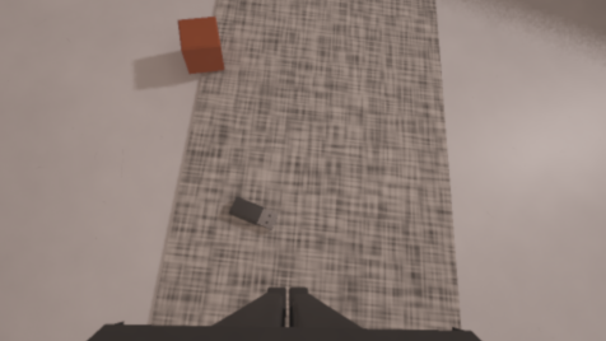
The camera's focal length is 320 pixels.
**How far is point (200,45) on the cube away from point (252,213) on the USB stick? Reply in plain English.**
I get 136 millimetres.

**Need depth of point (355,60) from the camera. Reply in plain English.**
I'd say 297 millimetres.

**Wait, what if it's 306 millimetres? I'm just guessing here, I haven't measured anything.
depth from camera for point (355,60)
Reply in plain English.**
Roughly 297 millimetres from the viewpoint.

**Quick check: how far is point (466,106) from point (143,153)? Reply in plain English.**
Approximately 279 millimetres.

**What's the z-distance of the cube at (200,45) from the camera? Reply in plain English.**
246 millimetres or so.

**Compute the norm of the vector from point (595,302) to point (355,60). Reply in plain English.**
roughly 266 millimetres

